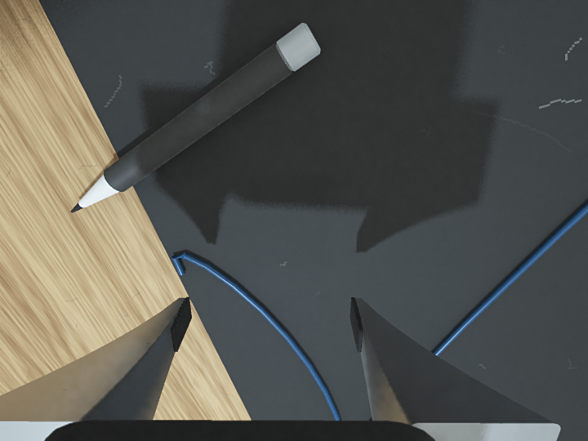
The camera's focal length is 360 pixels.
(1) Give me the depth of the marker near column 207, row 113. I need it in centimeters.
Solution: 13.3 centimeters
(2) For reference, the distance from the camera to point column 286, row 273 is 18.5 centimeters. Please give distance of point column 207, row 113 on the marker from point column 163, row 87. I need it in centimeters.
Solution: 2.6 centimeters
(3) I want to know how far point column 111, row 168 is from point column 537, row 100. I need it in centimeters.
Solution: 17.7 centimeters
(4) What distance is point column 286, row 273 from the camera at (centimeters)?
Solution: 18.5 centimeters
